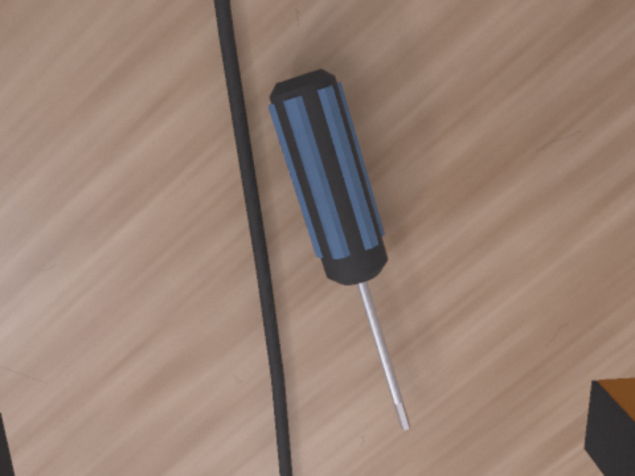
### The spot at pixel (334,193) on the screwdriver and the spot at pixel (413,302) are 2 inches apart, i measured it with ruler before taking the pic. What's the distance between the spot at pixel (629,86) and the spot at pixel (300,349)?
4.9 inches

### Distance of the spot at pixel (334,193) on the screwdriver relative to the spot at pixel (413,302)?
2 inches

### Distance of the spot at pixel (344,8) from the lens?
6.7 inches

